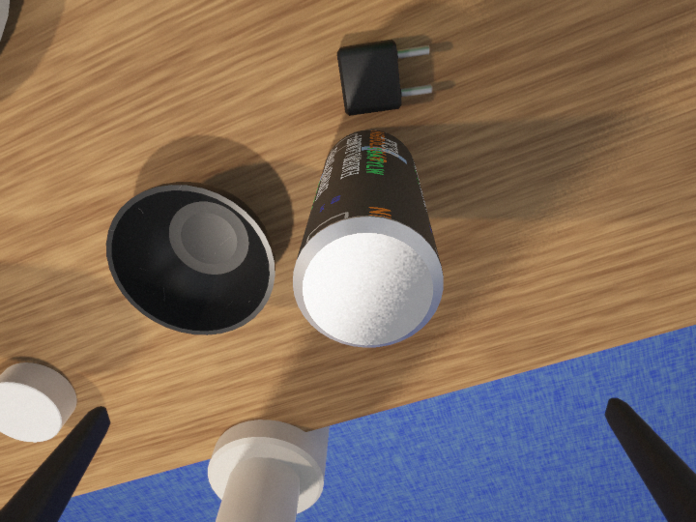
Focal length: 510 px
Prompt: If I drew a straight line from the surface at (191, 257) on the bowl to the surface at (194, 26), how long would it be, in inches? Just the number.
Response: 5.3

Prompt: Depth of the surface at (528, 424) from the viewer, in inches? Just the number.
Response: 61.9

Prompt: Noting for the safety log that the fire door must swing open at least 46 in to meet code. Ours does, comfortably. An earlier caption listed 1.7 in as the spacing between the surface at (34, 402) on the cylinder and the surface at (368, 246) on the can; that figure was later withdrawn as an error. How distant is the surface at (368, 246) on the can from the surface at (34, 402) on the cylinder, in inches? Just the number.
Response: 12.4

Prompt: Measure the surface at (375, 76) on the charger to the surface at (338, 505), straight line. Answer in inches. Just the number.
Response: 70.8

